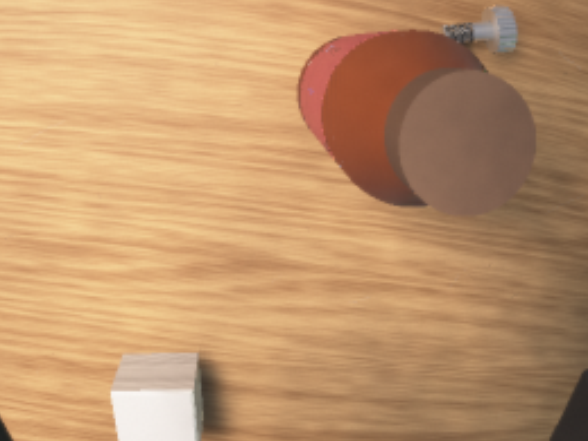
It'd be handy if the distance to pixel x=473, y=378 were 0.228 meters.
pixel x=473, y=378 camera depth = 0.287 meters
